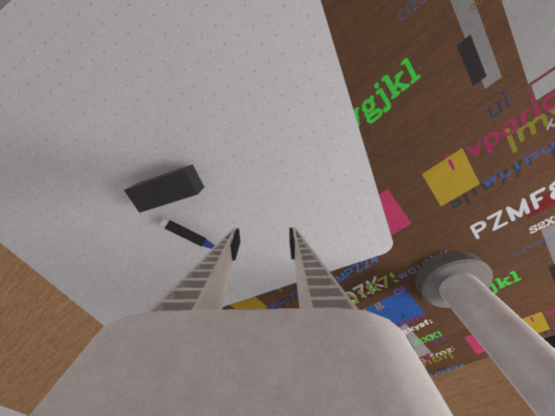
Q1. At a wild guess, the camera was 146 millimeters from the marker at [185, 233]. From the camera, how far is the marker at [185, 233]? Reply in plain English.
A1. Depth: 275 millimeters.

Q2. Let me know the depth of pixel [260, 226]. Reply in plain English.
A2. About 281 millimeters from the camera.

